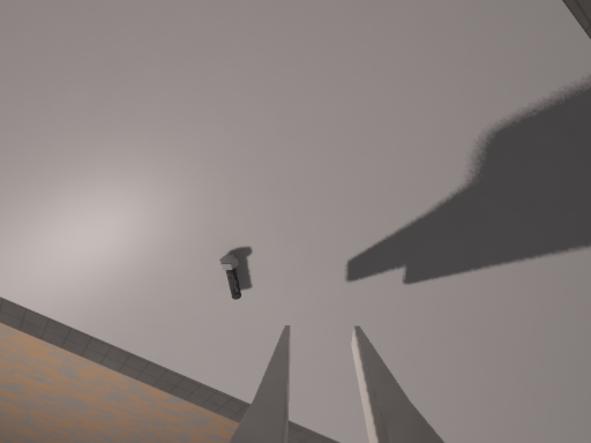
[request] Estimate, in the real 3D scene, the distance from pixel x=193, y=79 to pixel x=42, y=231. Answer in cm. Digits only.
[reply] 13.1
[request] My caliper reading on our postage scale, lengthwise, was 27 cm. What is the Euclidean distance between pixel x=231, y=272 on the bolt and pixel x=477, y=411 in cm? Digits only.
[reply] 24.3
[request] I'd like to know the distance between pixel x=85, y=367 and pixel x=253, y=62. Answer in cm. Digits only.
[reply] 241.8
